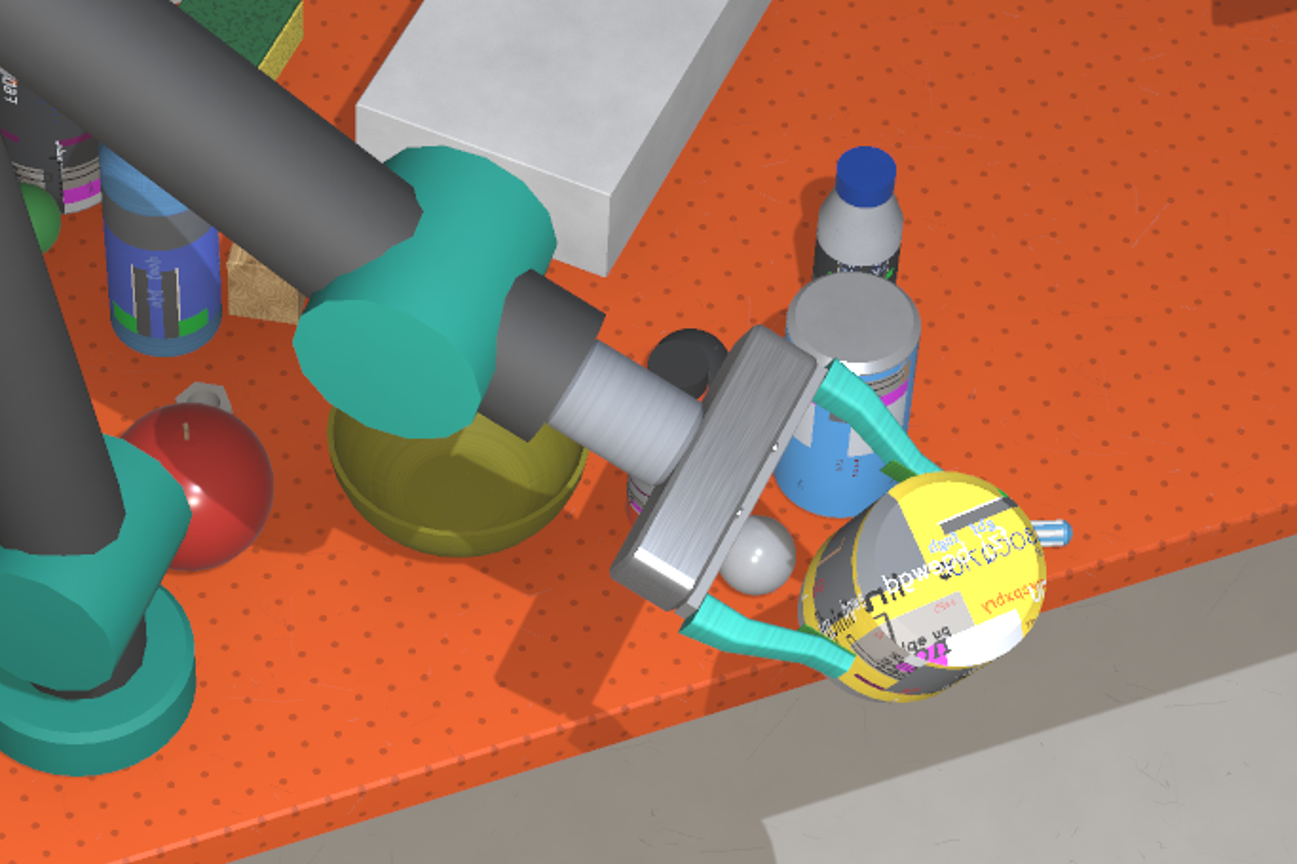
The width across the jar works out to 0.1 m.
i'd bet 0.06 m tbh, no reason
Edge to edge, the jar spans 0.1 m.
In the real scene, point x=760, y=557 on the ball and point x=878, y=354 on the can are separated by 0.12 m, point to point.
